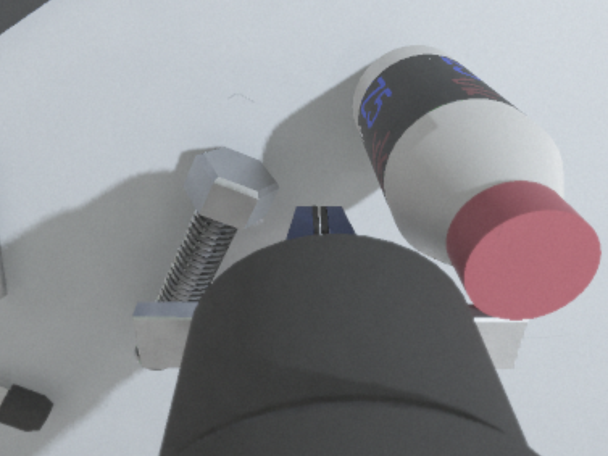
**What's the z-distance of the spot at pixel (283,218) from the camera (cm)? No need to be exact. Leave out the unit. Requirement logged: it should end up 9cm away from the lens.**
23

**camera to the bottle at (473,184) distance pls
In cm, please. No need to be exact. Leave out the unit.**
12

